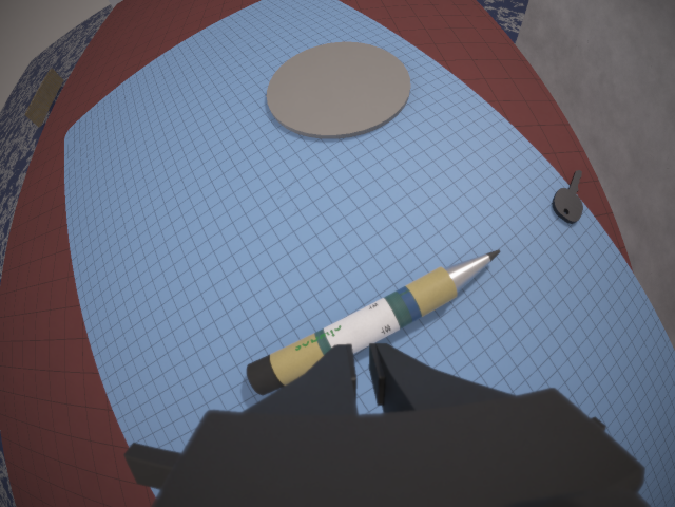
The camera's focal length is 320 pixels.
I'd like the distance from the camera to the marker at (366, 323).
about 13.5 centimetres
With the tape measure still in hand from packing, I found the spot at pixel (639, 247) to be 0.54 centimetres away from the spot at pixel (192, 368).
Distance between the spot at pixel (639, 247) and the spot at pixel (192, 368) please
0.54 centimetres can't be right. It looks like about 67.6 centimetres.
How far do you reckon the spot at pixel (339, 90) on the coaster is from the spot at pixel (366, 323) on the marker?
about 15.3 centimetres
